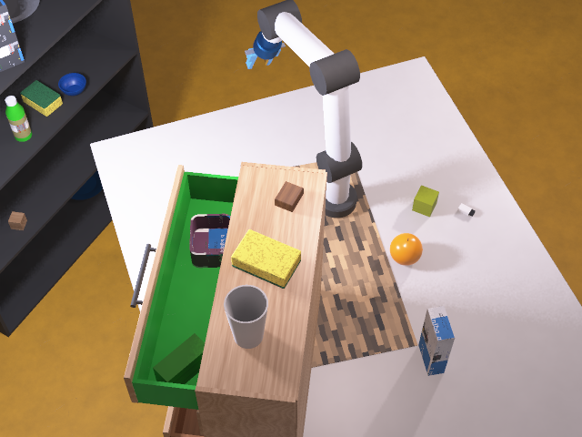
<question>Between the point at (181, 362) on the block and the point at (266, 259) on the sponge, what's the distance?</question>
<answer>0.25 m.</answer>
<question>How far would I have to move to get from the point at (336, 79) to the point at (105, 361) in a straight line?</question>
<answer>1.38 m.</answer>
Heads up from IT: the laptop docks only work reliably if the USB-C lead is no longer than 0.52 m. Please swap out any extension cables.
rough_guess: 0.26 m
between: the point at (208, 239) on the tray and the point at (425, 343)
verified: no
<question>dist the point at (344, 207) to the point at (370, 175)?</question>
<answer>0.16 m.</answer>
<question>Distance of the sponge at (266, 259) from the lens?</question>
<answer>1.69 m.</answer>
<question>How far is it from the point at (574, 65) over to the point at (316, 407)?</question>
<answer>2.25 m.</answer>
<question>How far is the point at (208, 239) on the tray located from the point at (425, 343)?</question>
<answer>0.58 m.</answer>
